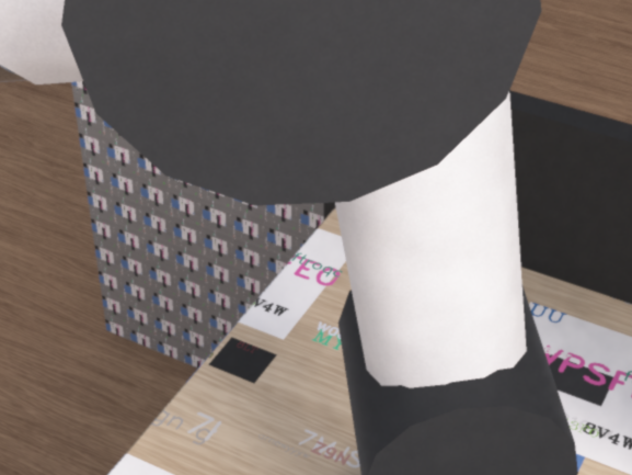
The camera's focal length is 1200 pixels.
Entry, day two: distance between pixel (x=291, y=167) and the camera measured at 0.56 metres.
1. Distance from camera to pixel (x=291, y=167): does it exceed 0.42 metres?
yes
